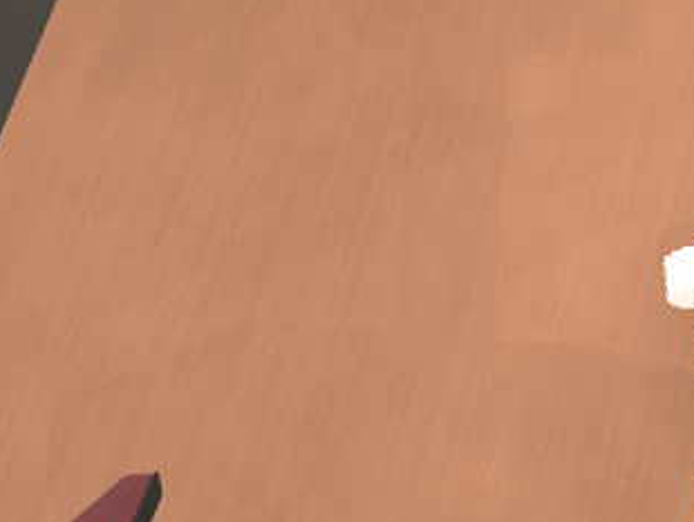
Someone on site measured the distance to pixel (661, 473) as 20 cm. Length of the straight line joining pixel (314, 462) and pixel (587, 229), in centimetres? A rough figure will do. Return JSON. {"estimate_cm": 8}
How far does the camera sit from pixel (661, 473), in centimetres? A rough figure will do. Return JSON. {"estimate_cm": 20}
